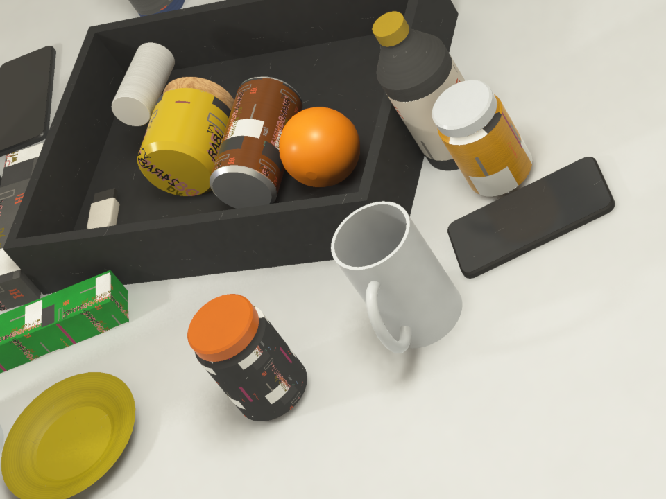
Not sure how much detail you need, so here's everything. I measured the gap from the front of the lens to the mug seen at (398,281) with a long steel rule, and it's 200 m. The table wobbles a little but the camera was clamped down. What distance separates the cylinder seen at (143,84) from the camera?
1.96 m.
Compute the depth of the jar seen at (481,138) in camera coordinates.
1.71 m.
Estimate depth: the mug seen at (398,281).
About 1.64 m, going by the photo. Is 200 m a typo?
